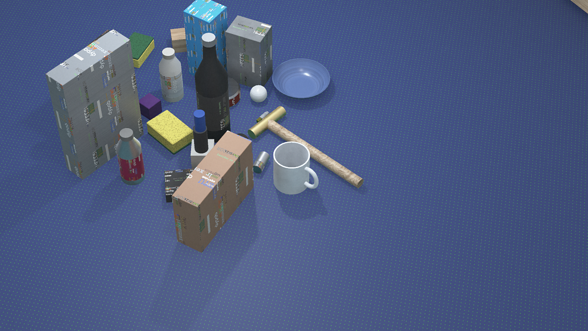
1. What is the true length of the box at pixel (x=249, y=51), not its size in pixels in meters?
0.18 m
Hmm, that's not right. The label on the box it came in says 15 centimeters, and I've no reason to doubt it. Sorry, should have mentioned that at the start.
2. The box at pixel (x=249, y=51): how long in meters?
0.15 m
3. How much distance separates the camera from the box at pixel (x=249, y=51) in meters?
2.14 m
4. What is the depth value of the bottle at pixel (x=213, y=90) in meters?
1.99 m
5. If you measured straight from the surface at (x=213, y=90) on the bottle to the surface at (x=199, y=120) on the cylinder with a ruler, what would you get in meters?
0.07 m
